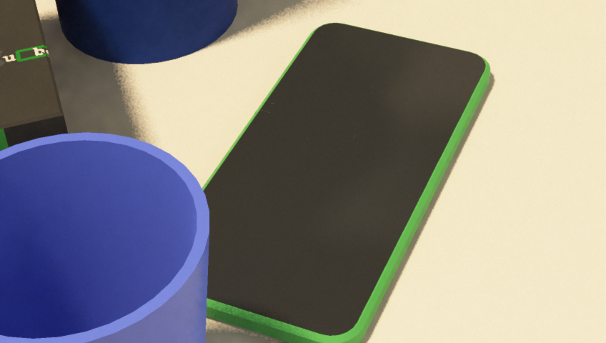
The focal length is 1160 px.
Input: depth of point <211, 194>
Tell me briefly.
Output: Approximately 0.399m.
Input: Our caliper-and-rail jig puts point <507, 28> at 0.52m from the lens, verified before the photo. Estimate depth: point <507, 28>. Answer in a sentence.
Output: That's 0.52m.
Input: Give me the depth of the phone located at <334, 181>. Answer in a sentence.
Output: The depth is 0.438m.
